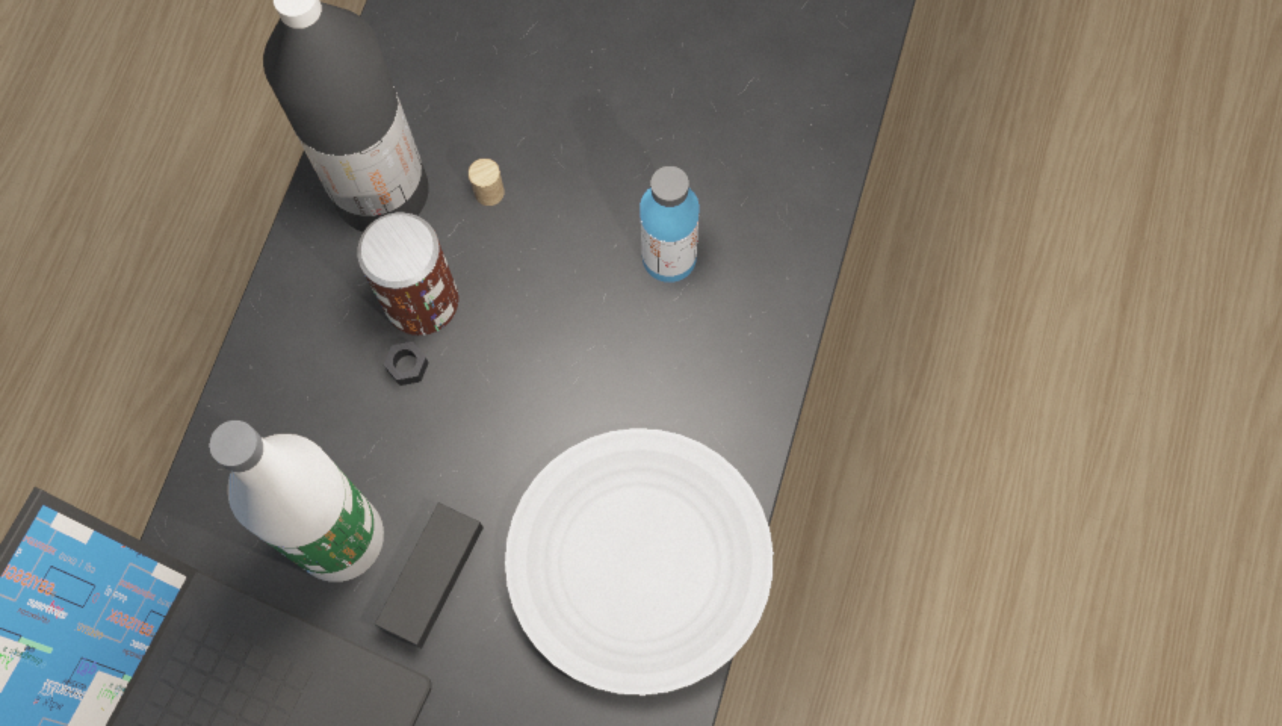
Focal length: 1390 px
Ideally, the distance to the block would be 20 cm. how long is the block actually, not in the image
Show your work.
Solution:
Distance from the camera ≈ 113.4 cm
Edge pixels: (398, 635), (461, 513)
Span in the image = sqrt((461 - 398)^2 + (635 - 513)^2) = 137 px
Actual span = distance from the camera * span in the image / focal length = 113.4 * 137 / 1390 = 11.2 cm
